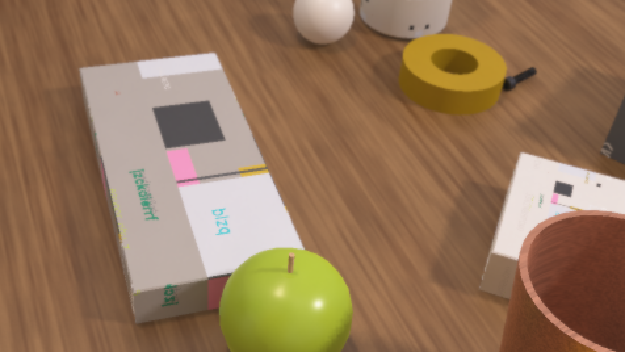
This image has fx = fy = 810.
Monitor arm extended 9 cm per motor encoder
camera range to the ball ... 55.6 cm
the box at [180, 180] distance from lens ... 43.6 cm
